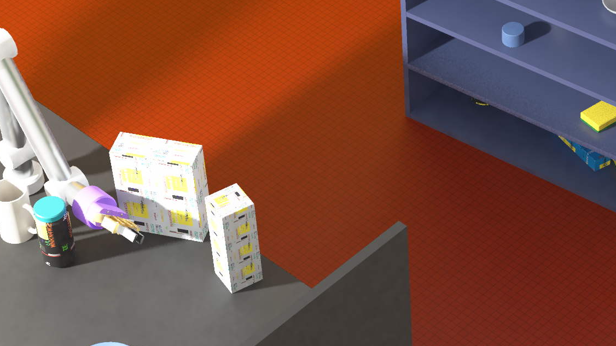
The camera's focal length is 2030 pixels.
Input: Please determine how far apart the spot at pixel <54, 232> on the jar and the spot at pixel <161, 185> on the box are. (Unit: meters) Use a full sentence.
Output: The straight-line distance between the spot at pixel <54, 232> on the jar and the spot at pixel <161, 185> on the box is 0.22 metres.
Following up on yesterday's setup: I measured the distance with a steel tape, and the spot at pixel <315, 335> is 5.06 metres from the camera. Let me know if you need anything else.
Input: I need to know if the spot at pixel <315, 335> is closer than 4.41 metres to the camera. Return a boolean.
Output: False
